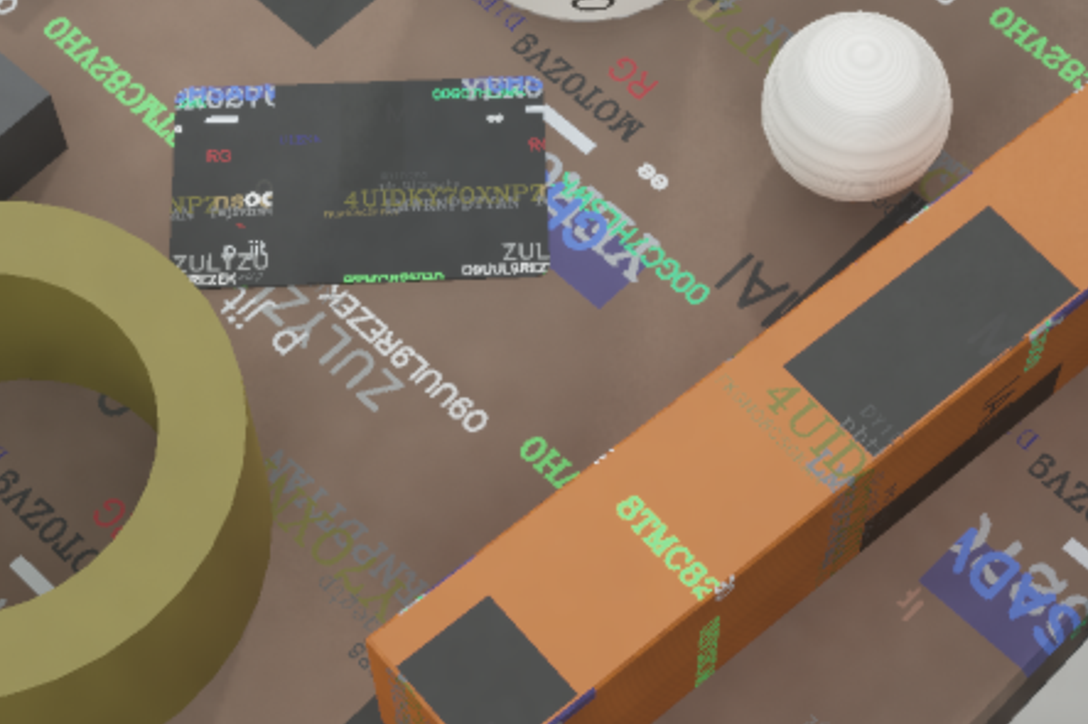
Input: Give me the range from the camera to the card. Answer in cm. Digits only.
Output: 61.9
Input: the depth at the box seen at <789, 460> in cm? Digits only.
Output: 53.6
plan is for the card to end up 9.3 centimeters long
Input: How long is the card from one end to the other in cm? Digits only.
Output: 8.6
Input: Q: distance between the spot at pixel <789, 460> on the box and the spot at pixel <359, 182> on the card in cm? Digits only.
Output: 13.9
